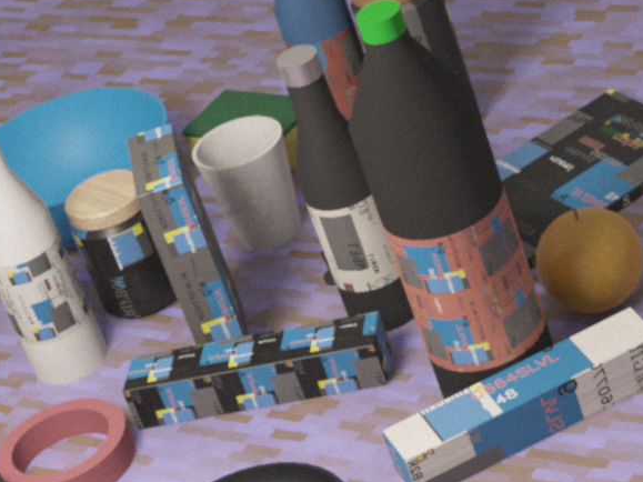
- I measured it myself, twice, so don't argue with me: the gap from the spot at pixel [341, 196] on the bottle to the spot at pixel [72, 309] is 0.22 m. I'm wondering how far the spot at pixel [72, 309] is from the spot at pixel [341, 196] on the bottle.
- I get 0.22 m.
